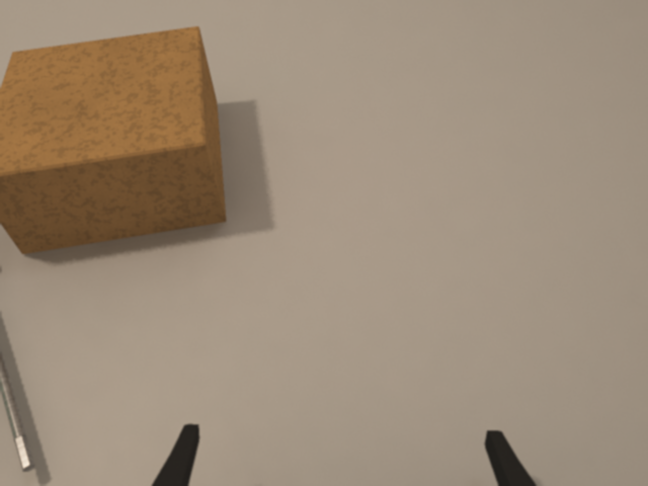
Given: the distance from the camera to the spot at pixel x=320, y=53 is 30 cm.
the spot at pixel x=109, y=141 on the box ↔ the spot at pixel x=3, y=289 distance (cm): 7
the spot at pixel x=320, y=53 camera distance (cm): 30
